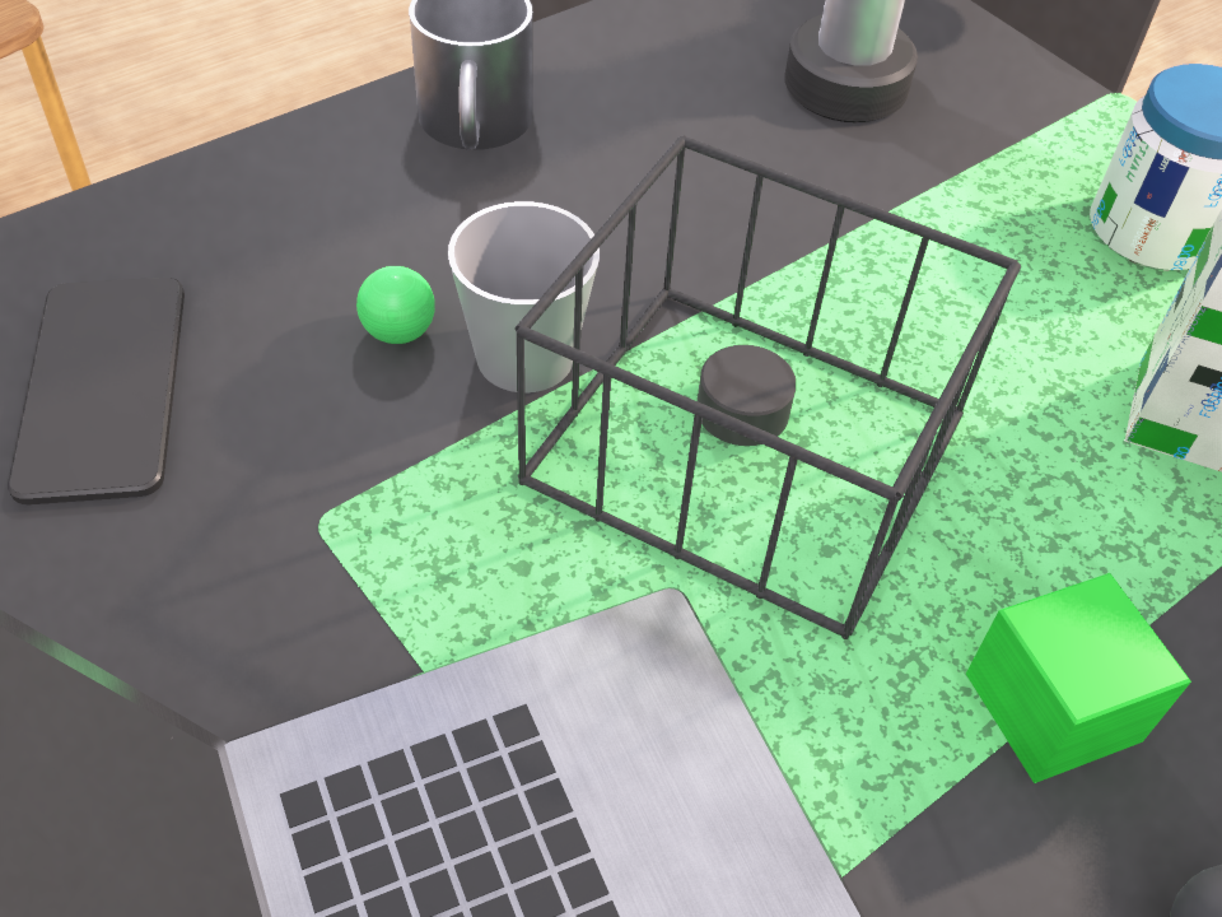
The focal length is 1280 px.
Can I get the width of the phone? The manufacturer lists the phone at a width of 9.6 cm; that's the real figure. 9.6 cm.
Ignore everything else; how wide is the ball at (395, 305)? 5.1 cm.
